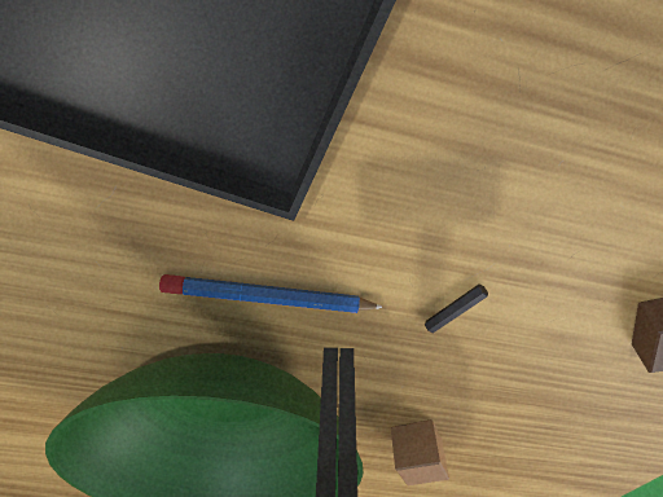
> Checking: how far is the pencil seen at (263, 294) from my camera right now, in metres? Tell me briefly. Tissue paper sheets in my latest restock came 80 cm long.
It's 0.238 m away.
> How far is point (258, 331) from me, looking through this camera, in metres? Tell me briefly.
About 0.273 m.
